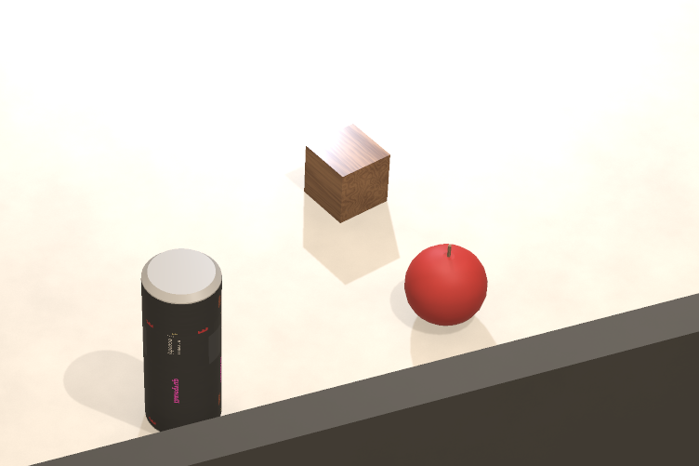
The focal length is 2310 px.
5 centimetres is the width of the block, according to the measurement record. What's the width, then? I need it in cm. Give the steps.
Physical size = 5.0 cm (given)
There's nothing to calculate: the width is 5.0 cm.
